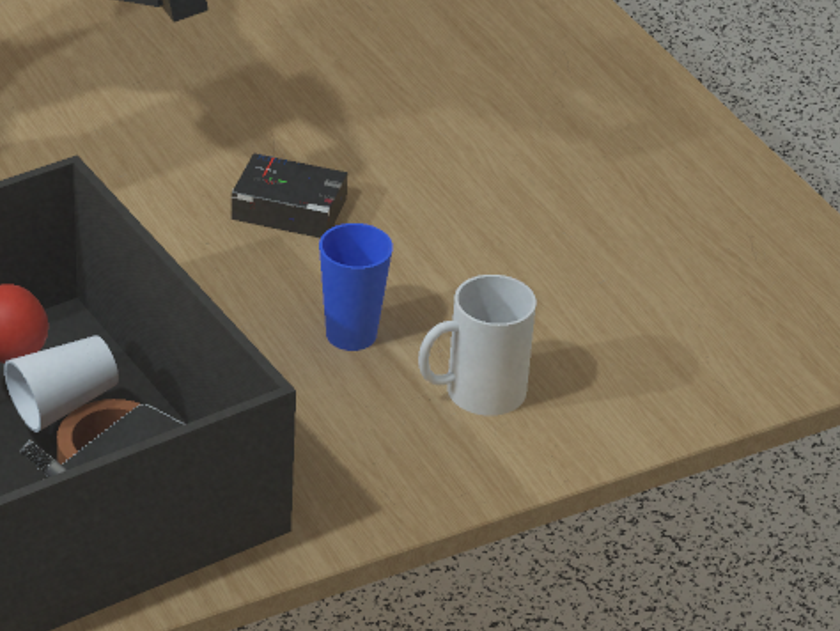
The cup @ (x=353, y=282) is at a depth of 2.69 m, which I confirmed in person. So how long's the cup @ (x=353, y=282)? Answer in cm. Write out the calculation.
Distance from the camera ≈ 269.0 cm (from the question)
Opposite edges: (356, 224), (356, 350)
Span in pixels = 350 - 224 = 126 px
Focal length ≈ 2760 px
Real span = distance from the camera · span in pixels / focal length = 269.0 · 126 / 2760 = 12.3 cm
